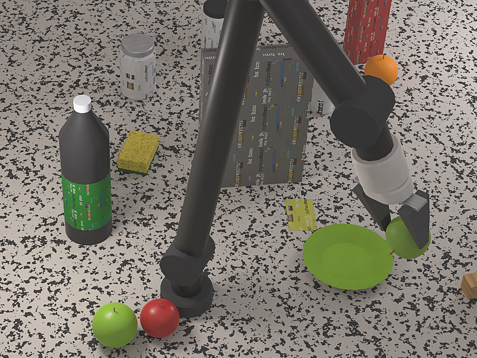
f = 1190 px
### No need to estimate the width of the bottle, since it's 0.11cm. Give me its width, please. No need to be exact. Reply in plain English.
About 9cm, going by the photo. Is 0.11cm a typo?

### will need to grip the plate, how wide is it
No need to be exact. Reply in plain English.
Approximately 17cm.

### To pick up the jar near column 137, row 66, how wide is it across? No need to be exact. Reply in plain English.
7cm, roughly.

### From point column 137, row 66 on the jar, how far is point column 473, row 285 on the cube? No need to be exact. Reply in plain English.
The distance is about 83cm.

